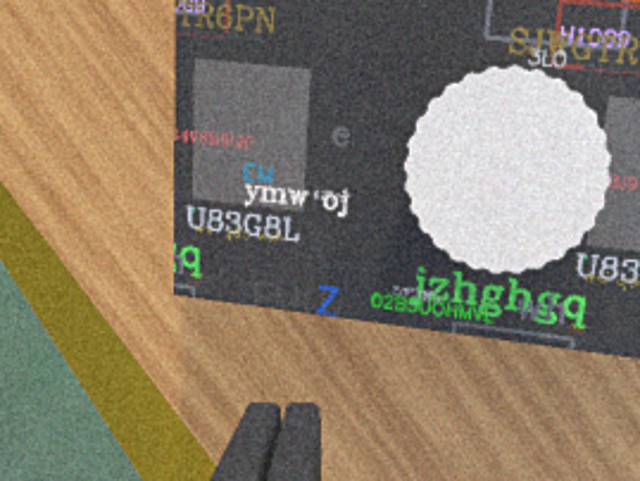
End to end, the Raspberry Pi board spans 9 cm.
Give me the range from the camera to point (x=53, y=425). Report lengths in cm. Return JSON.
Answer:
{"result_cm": 66.3}
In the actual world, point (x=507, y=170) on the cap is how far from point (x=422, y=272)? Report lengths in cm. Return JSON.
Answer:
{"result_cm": 2.7}
